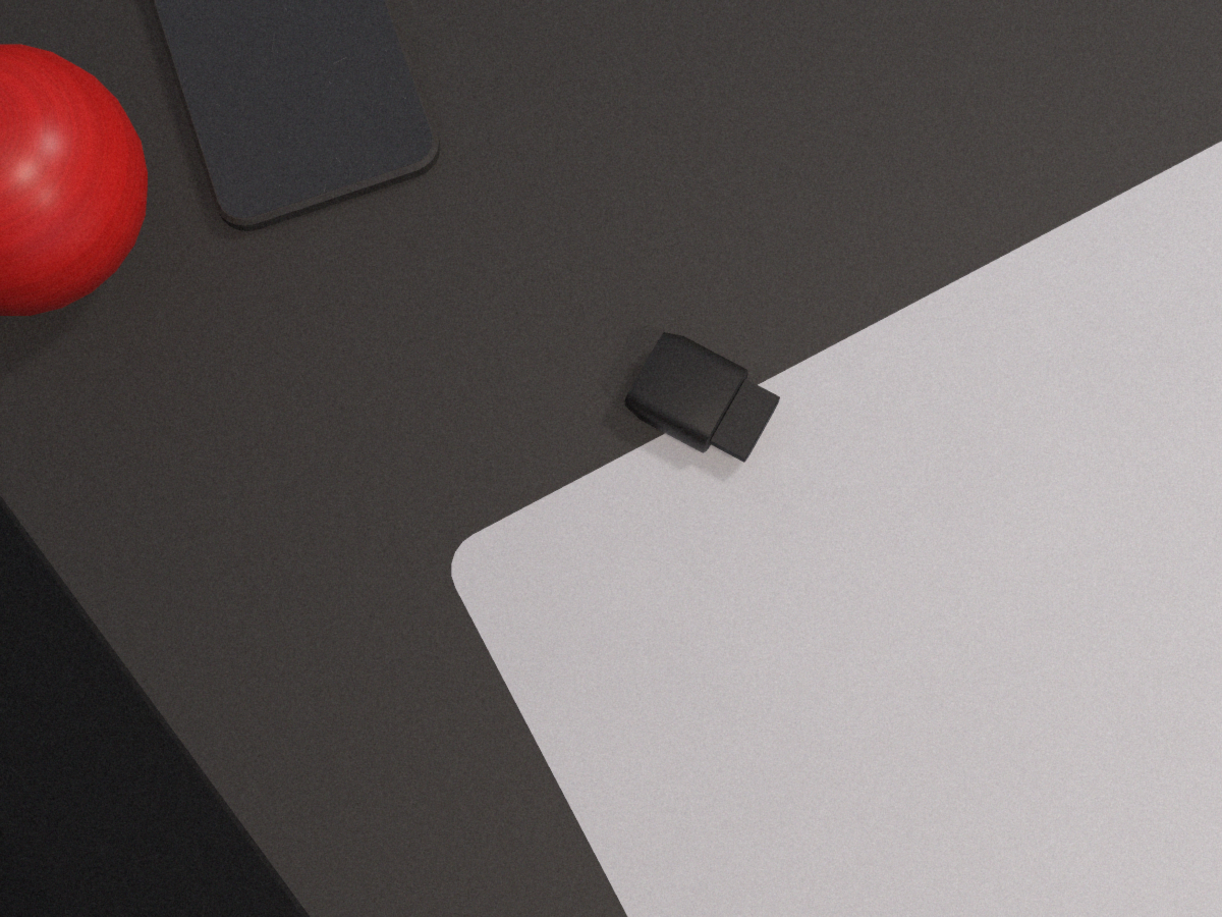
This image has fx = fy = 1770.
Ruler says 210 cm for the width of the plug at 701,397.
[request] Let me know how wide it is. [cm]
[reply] I think there's been a mix-up: it looks like 3 cm, not 210 cm.
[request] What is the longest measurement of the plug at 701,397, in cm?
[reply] 4.3 cm
